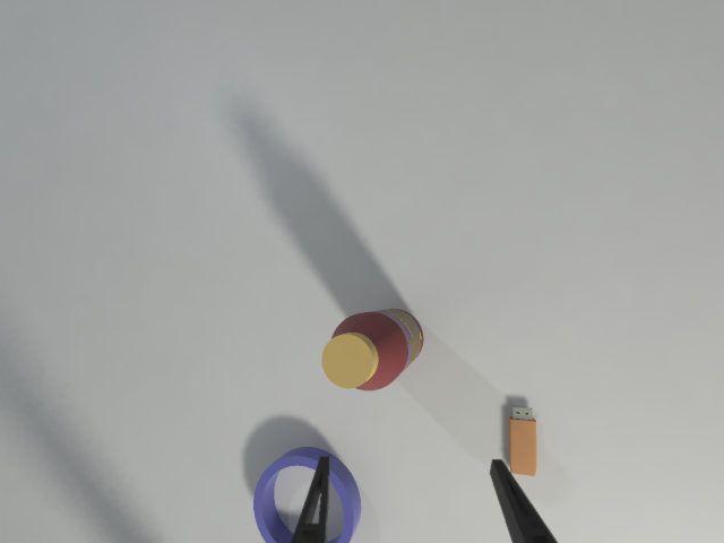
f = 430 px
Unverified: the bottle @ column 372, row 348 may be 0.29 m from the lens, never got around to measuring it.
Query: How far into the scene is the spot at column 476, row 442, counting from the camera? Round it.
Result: 0.36 m or so.
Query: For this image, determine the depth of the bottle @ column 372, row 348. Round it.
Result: Maybe 0.24 m.
